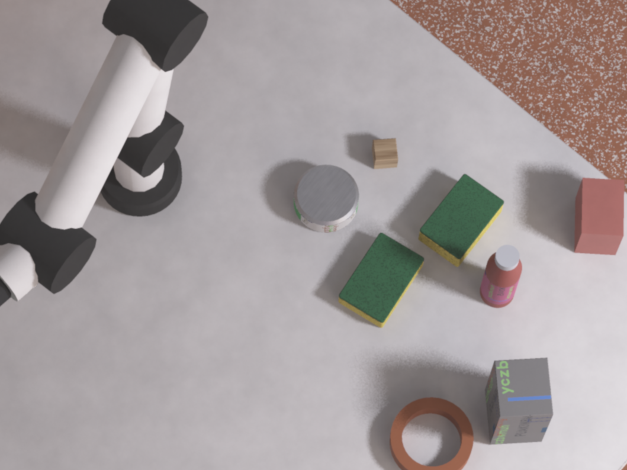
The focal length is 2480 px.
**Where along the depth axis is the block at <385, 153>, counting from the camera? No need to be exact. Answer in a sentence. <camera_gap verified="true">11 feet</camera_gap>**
The block at <385, 153> is at a depth of 11 feet.

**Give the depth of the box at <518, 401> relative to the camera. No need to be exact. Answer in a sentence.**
In camera coordinates, the box at <518, 401> has a depth of 10 feet.

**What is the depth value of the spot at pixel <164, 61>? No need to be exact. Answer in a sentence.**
Relative to the camera, the spot at pixel <164, 61> sits at a depth of 10 feet.

